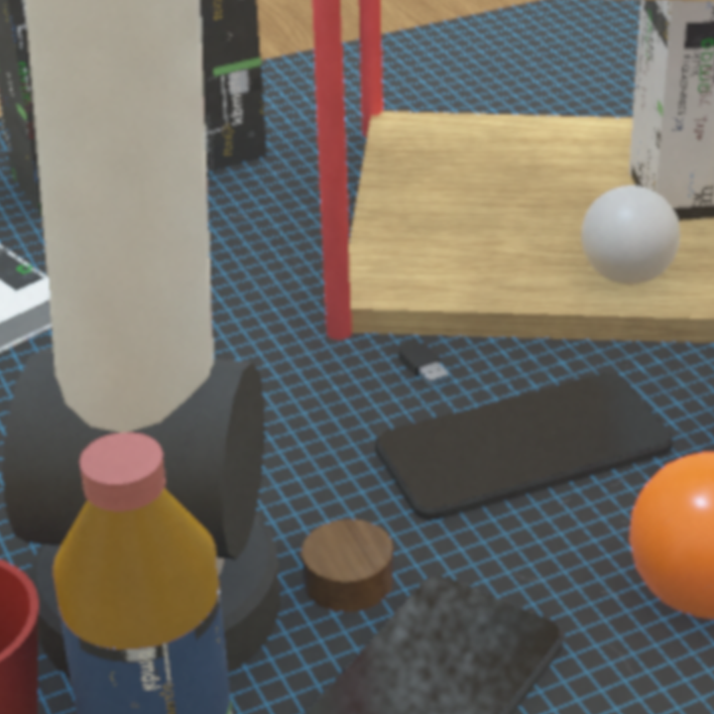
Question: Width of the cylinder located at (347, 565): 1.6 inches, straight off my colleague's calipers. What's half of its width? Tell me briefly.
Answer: That comes to 0.8 inches.

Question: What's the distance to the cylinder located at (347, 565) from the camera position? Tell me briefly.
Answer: 31.3 inches.

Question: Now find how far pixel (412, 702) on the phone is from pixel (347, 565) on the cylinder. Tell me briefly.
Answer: Straight line: 3.1 inches.

